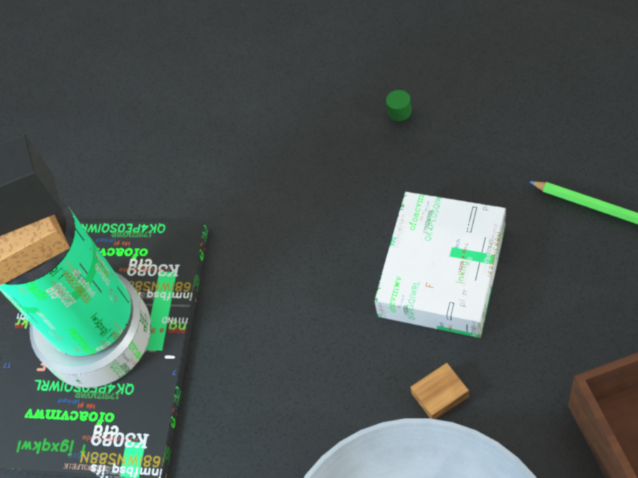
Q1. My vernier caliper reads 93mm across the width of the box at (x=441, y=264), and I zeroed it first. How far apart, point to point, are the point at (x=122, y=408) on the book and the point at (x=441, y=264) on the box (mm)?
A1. Straight line: 309mm.

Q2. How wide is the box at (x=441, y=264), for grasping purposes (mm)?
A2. 93mm

